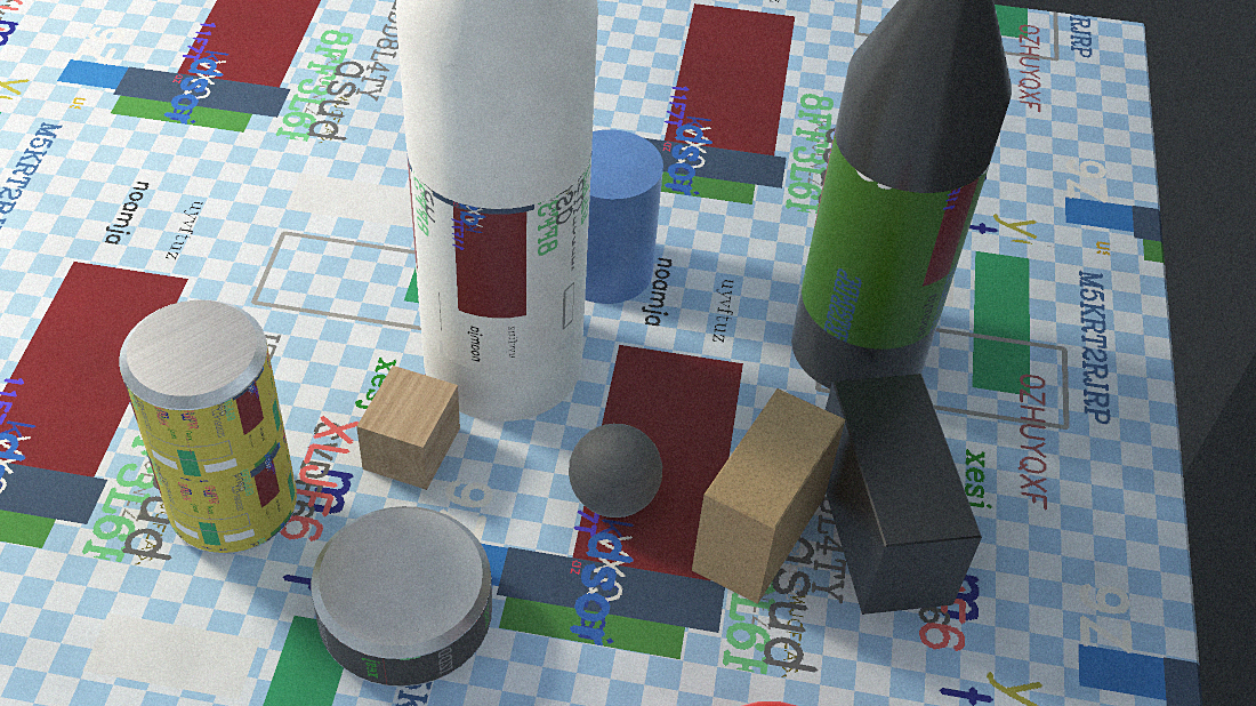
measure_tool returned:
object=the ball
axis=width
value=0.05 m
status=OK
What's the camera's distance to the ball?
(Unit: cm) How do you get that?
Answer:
Actual size ≈ 5.0 cm (given)
Endpoints: (569, 470), (661, 470)
Size in pixels = 661 - 569 = 92 px
Focal length ≈ 1490 px
Depth = focal length × actual size / size in pixels = 1490 × 5.0 / 92 = 81.0 cm
